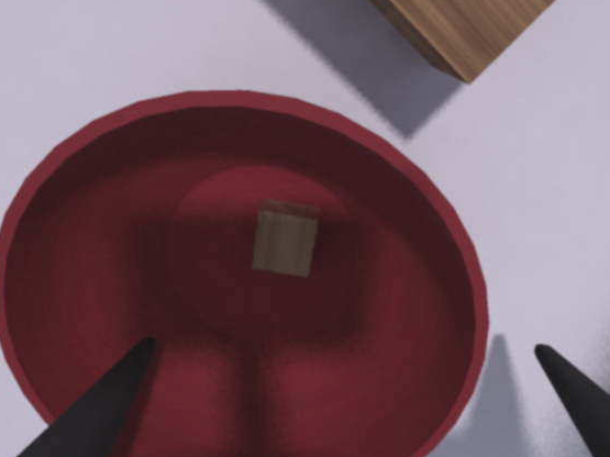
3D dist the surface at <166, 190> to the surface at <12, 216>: 4 cm
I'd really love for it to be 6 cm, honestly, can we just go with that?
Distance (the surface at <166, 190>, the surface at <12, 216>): 4 cm
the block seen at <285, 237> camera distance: 14 cm
